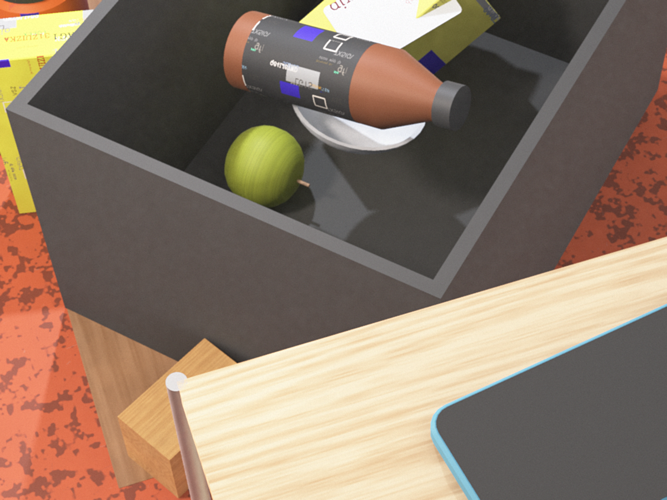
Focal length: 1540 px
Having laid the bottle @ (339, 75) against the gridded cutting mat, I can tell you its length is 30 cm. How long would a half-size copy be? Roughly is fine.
15 cm

